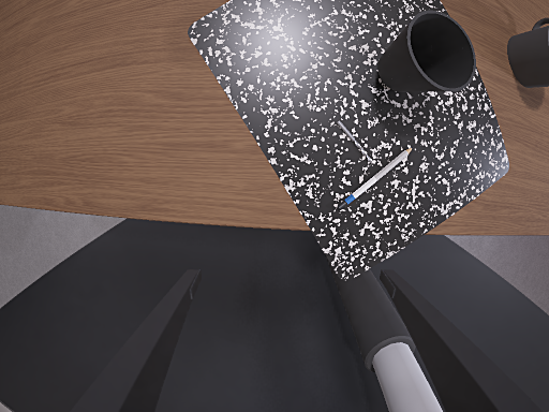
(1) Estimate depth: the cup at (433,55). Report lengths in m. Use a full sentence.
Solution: The range from the camera to the cup at (433,55) is 0.213 m.
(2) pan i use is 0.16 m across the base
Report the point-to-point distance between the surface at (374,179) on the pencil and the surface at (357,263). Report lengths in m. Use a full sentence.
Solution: Taking depth into account, the surface at (374,179) on the pencil and the surface at (357,263) are 0.111 m apart.
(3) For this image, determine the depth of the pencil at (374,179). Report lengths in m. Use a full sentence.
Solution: The camera sees the pencil at (374,179) at a depth of 0.287 m.
